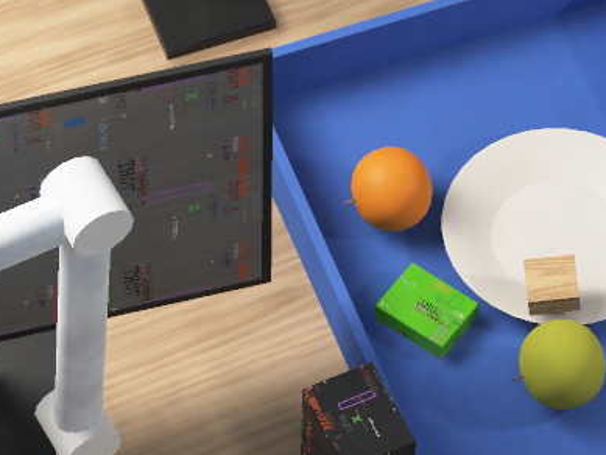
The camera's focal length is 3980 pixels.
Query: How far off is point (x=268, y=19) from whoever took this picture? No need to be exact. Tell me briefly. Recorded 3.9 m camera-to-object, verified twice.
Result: The camera is separated from point (x=268, y=19) by 3.9 m.
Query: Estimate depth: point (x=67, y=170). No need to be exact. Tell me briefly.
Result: The distance from the camera to point (x=67, y=170) is 3.2 m.
